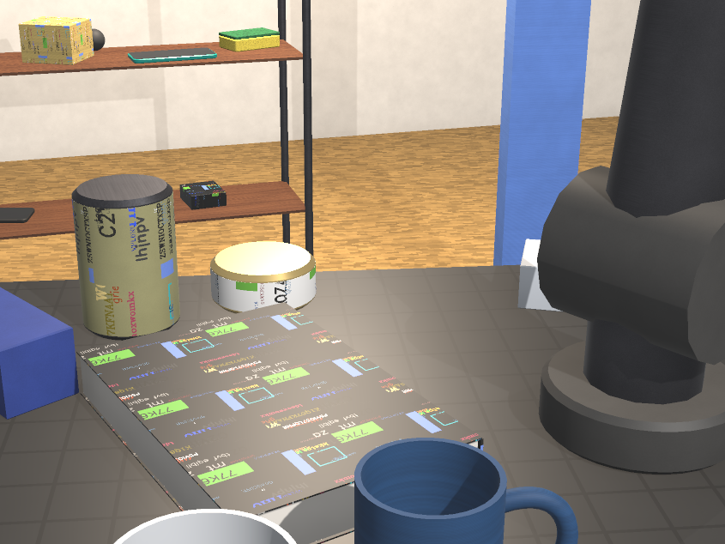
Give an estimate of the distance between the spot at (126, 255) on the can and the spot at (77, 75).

around 301.7 cm

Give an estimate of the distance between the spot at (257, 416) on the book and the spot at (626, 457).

around 21.9 cm

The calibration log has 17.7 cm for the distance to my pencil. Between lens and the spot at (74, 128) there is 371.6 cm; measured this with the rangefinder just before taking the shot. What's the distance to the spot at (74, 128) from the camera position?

371.6 cm

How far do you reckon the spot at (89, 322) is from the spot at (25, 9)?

around 296.5 cm

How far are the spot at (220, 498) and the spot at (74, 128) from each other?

around 330.9 cm

